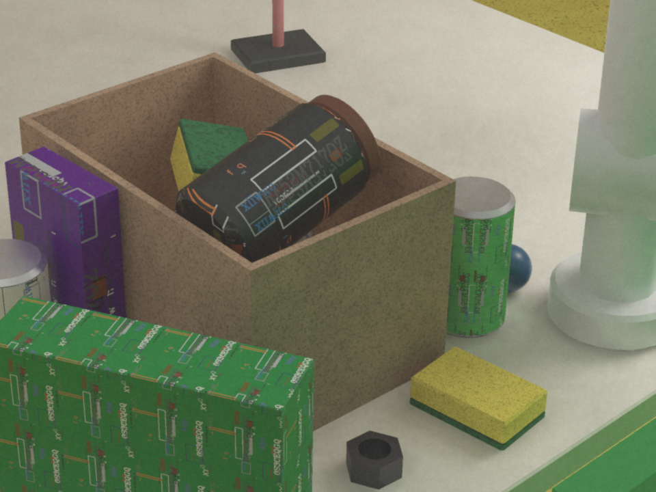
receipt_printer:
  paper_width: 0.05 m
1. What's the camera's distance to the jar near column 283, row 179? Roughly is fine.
Maybe 1.16 m.
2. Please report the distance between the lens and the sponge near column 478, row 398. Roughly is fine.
Roughly 1.22 m from the viewpoint.
